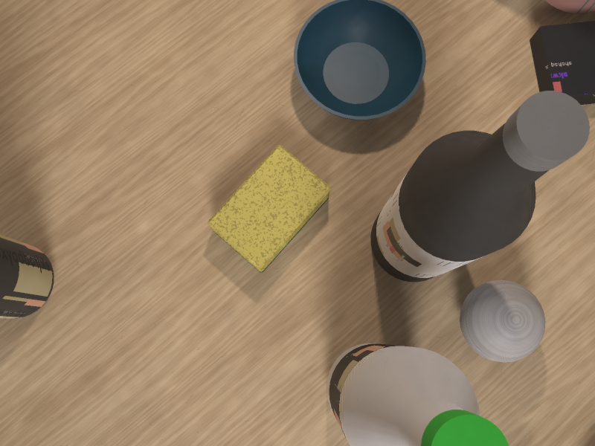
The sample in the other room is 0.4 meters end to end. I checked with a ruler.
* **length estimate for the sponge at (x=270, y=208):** 0.093 meters
